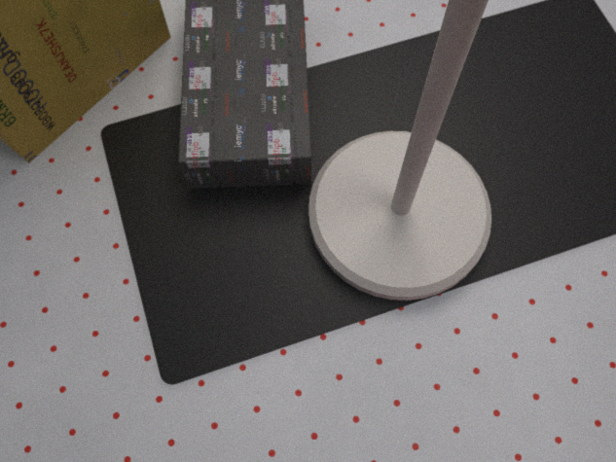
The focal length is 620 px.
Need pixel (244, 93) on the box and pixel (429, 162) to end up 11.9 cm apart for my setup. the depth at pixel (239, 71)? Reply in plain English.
46.2 cm, roughly.
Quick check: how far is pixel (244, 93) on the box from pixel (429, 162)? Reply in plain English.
It's about 14.6 cm.
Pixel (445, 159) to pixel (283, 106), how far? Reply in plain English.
It comes to 12.6 cm.
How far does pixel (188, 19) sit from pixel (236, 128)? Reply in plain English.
My estimate is 10.7 cm.
